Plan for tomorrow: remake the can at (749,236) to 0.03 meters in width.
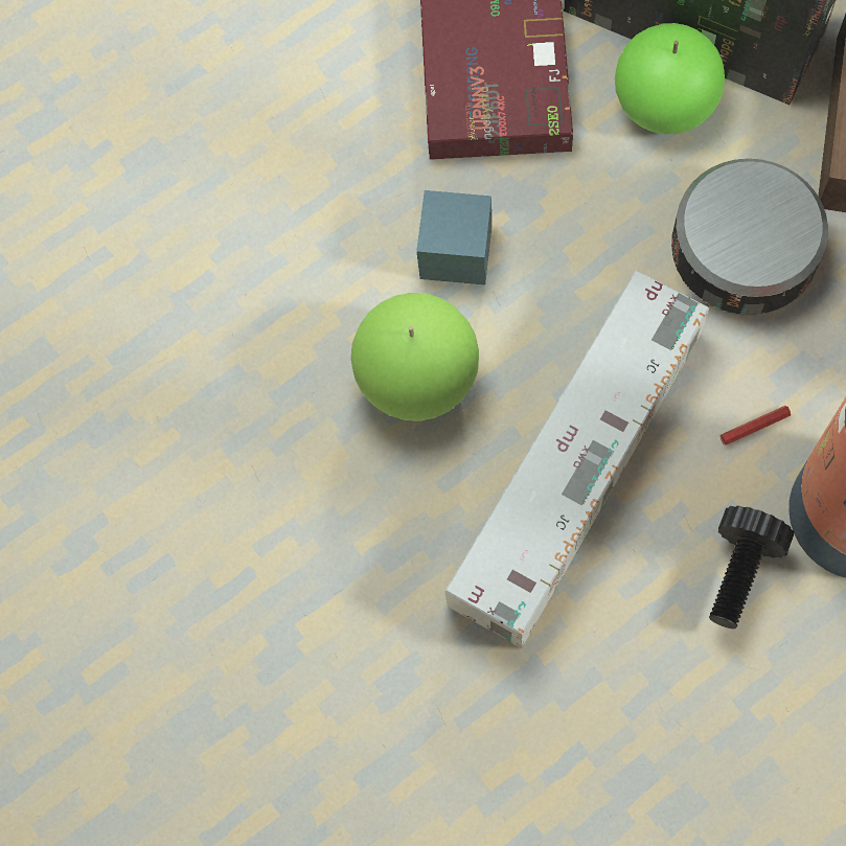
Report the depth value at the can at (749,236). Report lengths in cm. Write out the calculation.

Physical size ≈ 8.3 cm
Edge pixels: (675, 218), (822, 255)
Apparent size = √((822 - 675)² + (255 - 218)²) = 152 px
Focal length ≈ 1580 px
Depth = focal length · physical size / apparent size = 1580 · 8.3 / 152 = 86.3 cm
